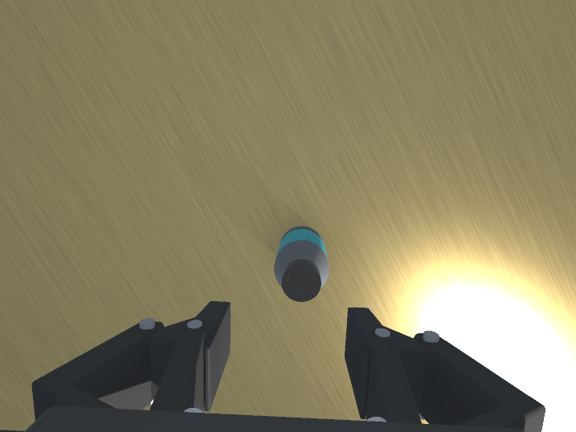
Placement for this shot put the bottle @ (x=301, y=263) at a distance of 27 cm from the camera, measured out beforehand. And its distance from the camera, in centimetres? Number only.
27
